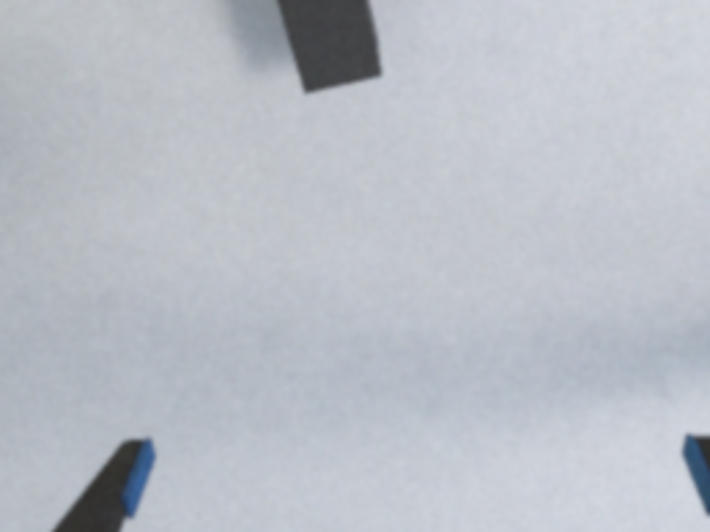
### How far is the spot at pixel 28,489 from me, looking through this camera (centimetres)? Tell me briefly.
65.6 cm.

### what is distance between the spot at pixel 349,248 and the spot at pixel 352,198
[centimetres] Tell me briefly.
approx 3.8 cm

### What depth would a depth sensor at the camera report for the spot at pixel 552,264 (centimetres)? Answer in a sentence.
It's about 53.8 cm away.

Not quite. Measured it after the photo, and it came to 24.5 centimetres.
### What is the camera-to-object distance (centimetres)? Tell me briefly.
According to the information above, 24.5 cm.

